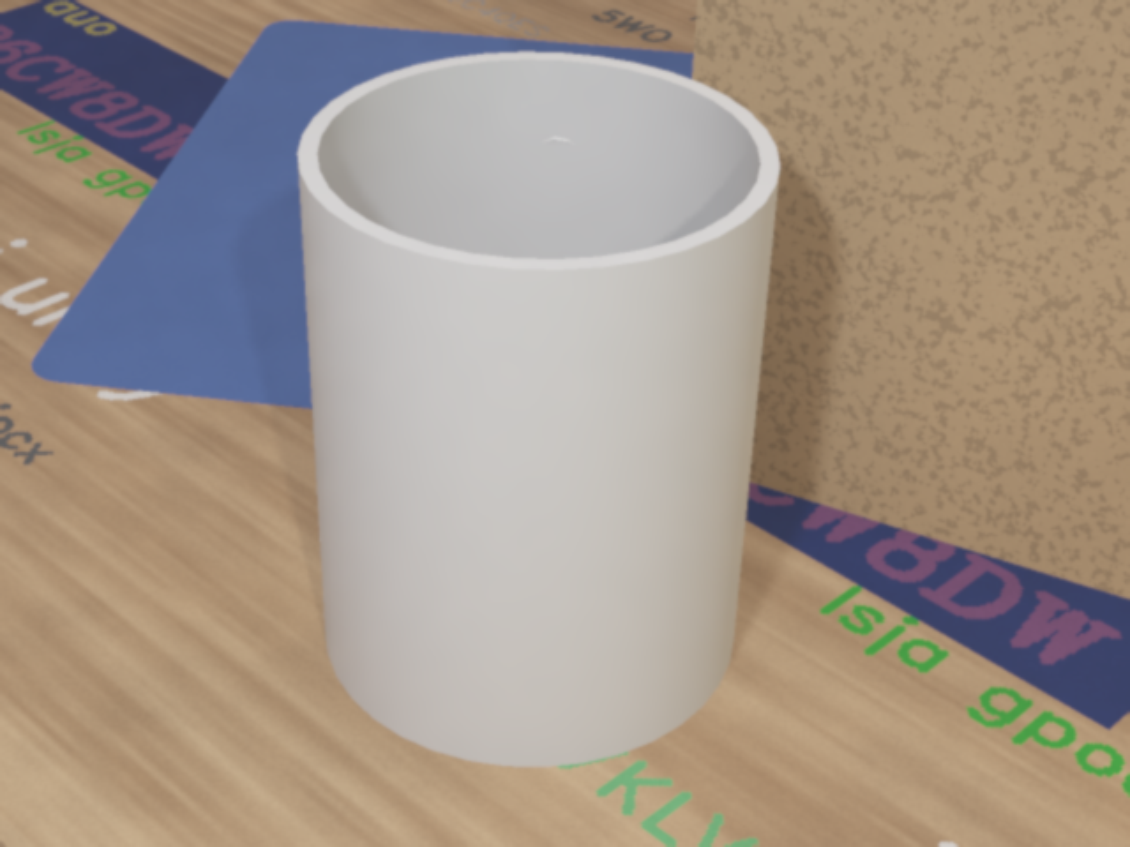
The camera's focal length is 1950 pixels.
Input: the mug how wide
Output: approx. 2.9 inches
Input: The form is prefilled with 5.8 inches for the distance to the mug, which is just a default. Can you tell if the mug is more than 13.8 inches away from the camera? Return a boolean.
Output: false
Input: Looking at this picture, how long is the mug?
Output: approx. 4.8 inches
